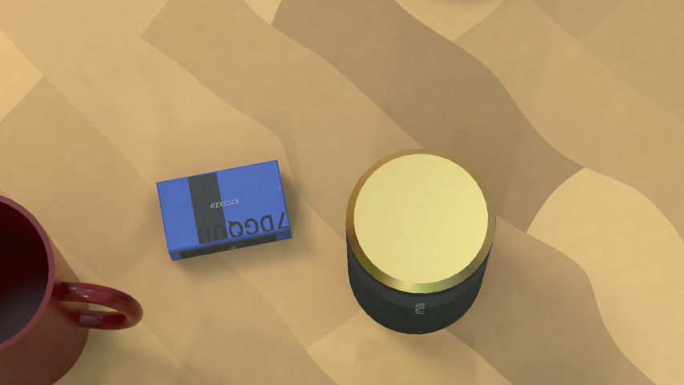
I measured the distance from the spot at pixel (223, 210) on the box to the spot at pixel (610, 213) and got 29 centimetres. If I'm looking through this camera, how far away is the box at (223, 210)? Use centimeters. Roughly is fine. 131 centimetres
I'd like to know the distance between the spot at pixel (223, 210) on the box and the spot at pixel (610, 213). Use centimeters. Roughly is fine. 29 centimetres
